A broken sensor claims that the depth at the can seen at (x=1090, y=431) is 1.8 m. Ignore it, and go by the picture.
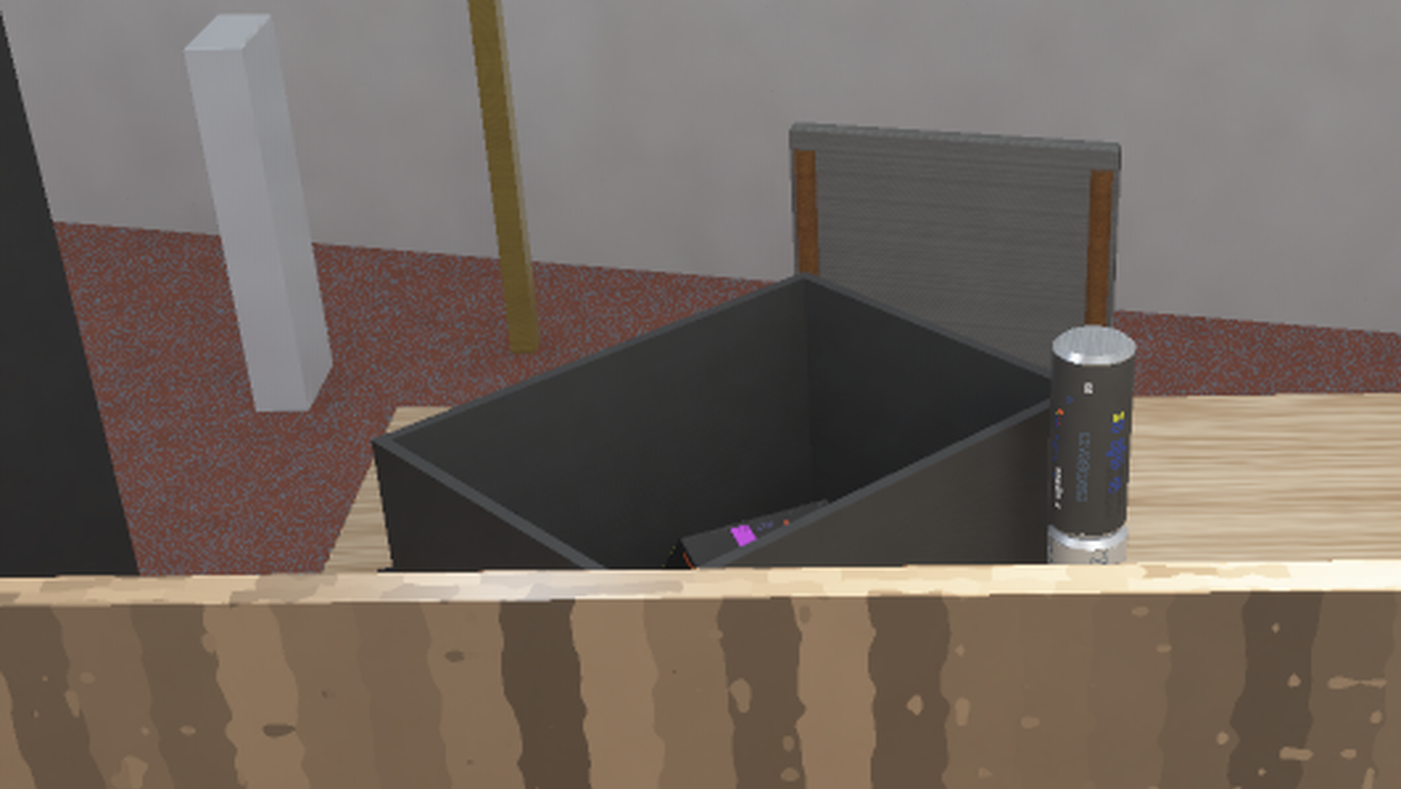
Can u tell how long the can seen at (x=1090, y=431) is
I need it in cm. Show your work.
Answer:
Distance ~ 132.2 cm
Edges: (1087, 539), (1094, 328)
Size in the image = sqrt((1094 - 1087)**2 + (539 - 328)**2) = 211 px
Focal length ~ 2040 px
True size = distance * size in the image / focal length = 132.2 * 211 / 2040 = 13.7 cm
